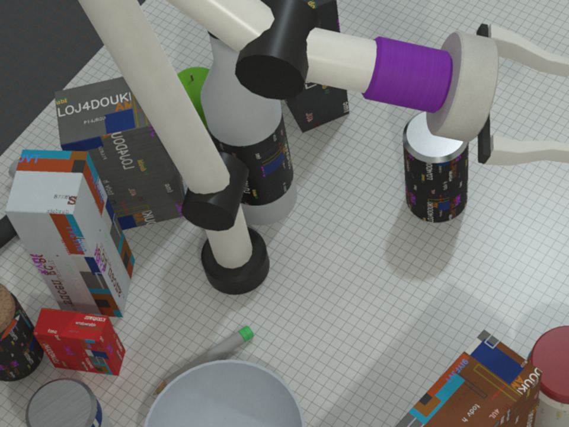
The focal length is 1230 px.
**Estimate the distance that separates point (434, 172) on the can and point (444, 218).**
89 mm

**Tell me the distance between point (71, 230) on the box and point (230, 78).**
206 mm

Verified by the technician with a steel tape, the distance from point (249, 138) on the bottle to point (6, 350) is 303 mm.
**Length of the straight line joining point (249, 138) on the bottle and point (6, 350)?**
303 mm

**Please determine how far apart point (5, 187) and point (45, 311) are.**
229 mm

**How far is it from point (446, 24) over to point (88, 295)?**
513 mm

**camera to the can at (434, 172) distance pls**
1168 mm

